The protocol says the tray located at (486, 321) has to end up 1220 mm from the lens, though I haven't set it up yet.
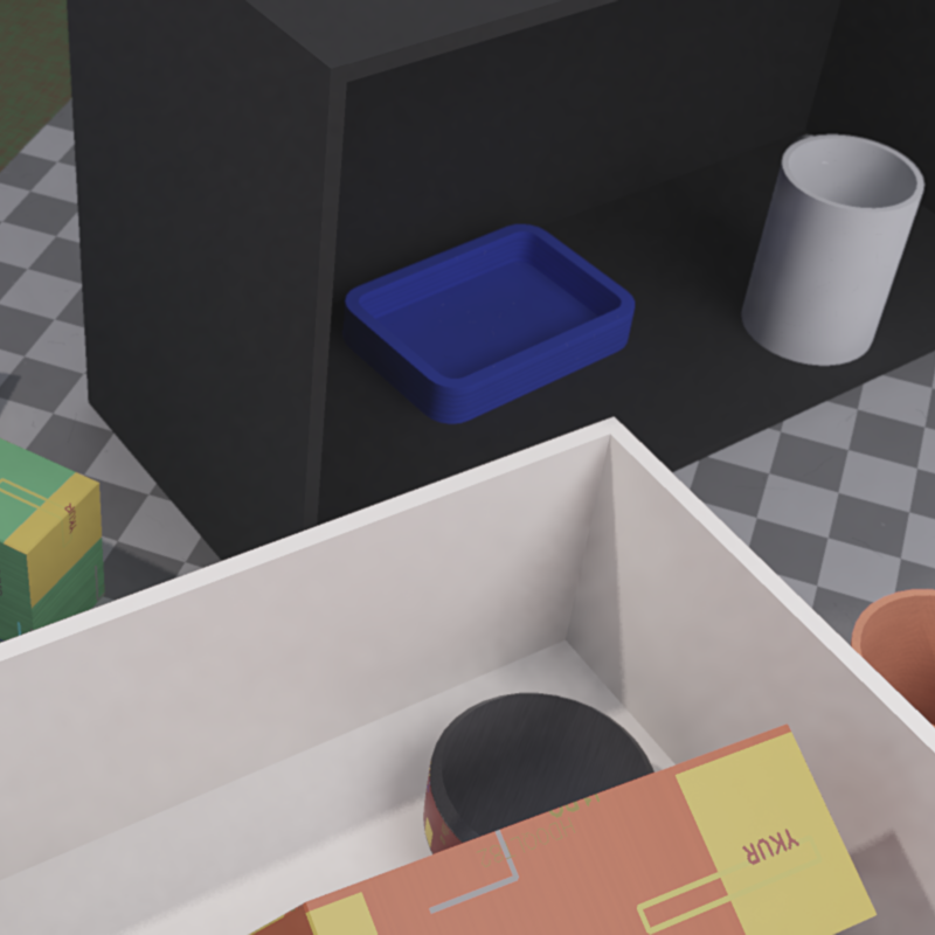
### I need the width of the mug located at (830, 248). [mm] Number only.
65

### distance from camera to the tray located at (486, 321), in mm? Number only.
885

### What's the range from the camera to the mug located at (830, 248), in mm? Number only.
830

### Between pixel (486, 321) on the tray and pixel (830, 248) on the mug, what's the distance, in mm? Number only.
171

